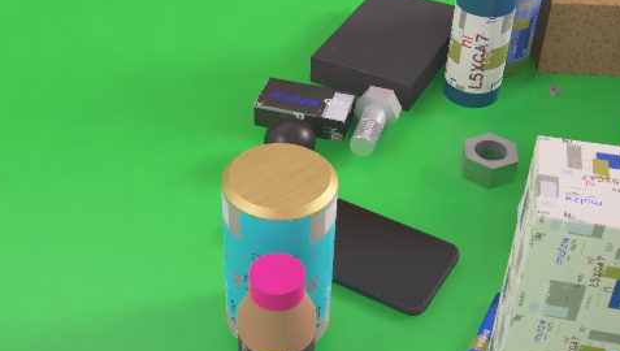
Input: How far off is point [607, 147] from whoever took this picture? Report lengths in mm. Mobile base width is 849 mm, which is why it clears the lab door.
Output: 453
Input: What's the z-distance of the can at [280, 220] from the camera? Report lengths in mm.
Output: 510
